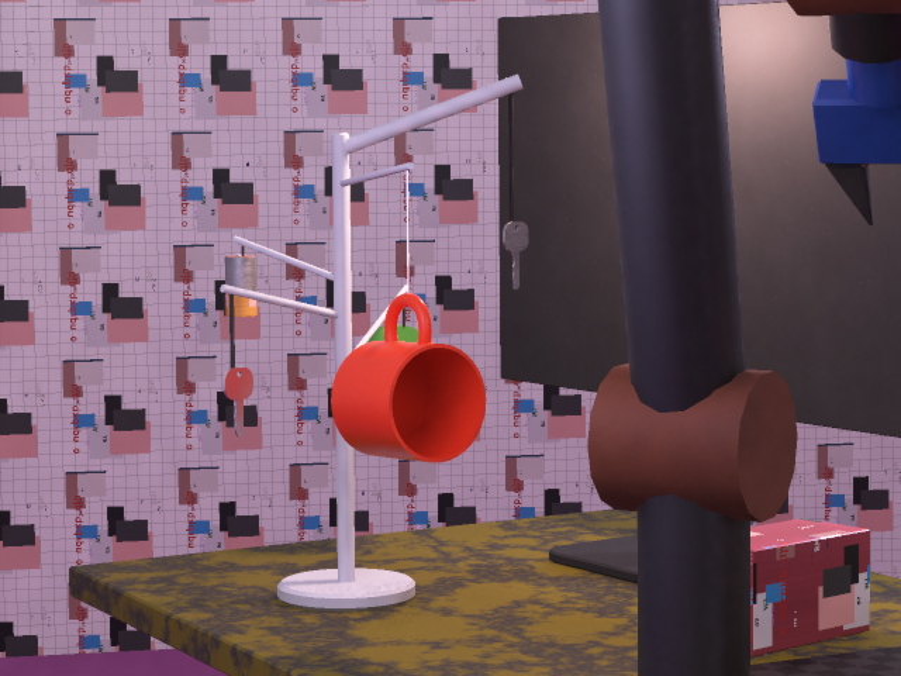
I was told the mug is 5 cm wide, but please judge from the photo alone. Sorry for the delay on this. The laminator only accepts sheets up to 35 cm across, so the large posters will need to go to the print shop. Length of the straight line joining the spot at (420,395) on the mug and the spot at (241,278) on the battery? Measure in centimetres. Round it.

about 24 cm

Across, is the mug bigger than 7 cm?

yep

